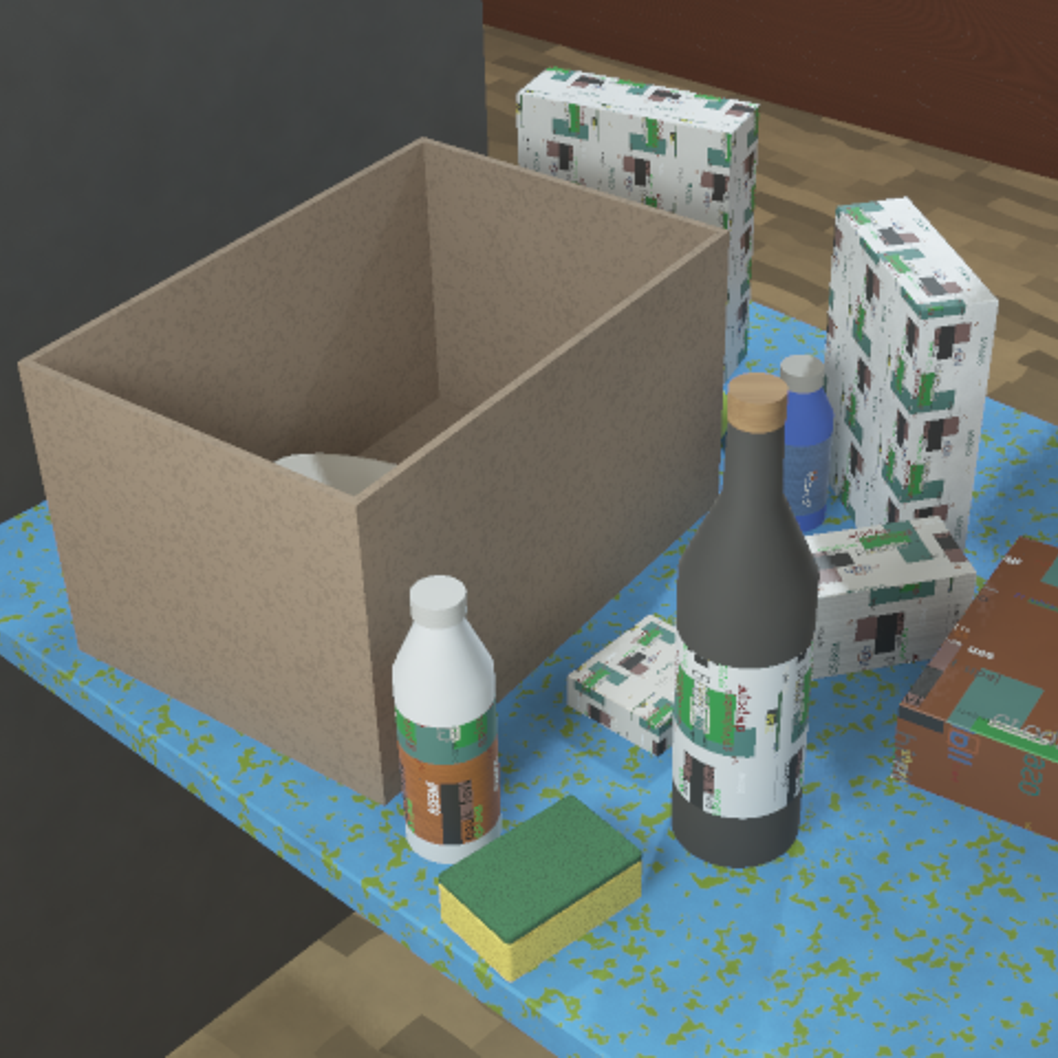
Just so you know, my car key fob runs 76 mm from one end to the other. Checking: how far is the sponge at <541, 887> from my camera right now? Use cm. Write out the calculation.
Real size ≈ 10.3 cm
Opposite edges: (462, 936), (618, 833)
Size in pixels = √((618 − 462)² + (936 − 833)²) = 187 px
Focal length ≈ 1910 px
Depth = focal length × real size ÷ size in pixels = 1910 × 10.3 ÷ 187 = 105.2 cm
